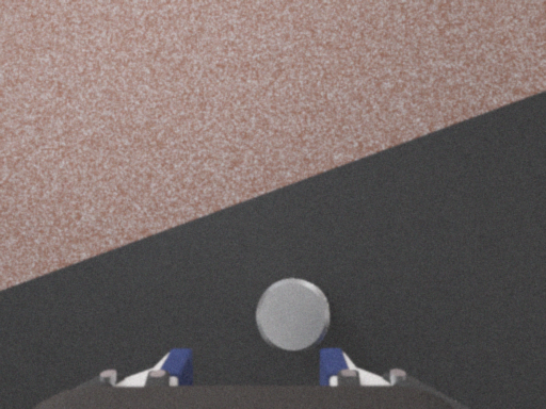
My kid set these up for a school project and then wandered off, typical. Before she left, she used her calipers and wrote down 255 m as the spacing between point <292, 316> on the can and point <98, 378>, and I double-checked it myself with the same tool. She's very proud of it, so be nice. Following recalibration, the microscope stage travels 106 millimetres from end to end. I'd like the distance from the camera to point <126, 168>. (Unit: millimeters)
Close to 1465 millimetres.
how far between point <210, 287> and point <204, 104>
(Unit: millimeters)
The distance is about 1094 millimetres.
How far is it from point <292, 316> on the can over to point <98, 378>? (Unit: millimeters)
255 m can't be right. It looks like about 255 millimetres.
